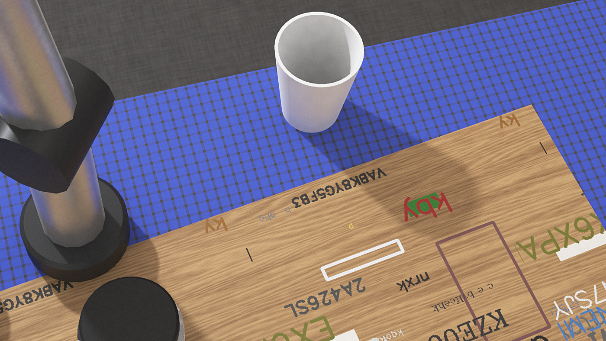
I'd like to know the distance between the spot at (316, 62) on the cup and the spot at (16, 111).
14.3 in
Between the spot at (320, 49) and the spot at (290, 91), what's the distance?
2.6 in
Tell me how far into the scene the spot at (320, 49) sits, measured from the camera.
40.1 in
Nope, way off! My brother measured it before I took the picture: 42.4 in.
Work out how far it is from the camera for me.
42.4 in
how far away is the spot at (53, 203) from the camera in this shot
35.7 in
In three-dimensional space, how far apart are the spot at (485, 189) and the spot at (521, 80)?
5.3 in
